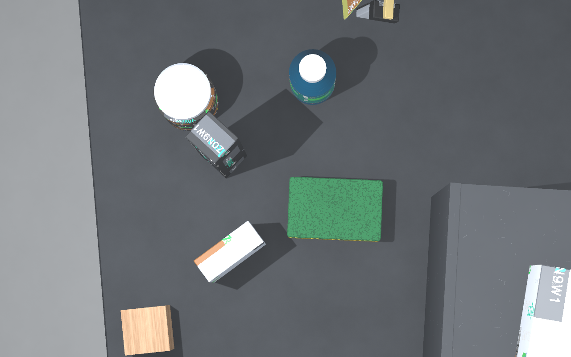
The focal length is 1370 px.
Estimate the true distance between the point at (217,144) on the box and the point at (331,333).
0.3 m
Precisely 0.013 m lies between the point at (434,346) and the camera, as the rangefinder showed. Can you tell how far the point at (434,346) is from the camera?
Roughly 1.46 m. The 0.013 m figure must have the wrong number or unit.
